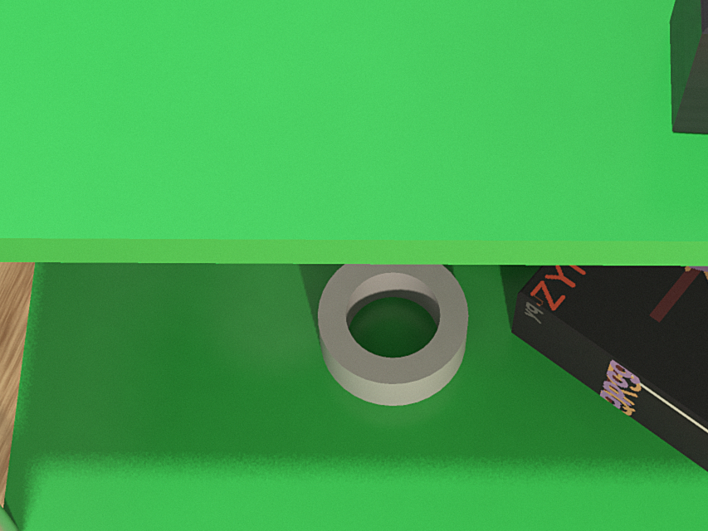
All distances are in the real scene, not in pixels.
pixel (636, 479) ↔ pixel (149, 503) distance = 16 cm
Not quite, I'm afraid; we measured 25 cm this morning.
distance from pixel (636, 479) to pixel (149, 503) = 25 cm
